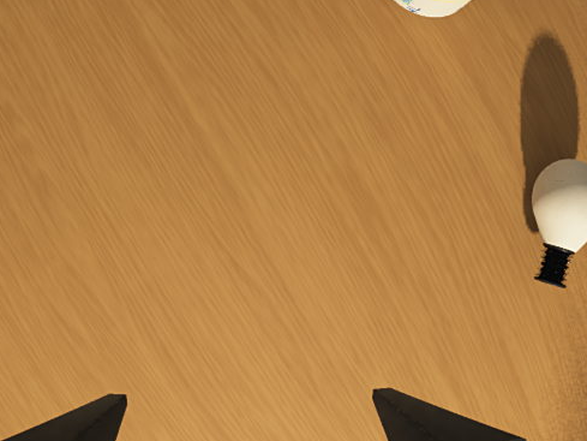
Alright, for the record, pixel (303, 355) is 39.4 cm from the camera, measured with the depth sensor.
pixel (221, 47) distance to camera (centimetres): 36.7
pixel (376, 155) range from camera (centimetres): 38.5
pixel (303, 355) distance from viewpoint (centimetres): 39.4
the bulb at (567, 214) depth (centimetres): 33.8
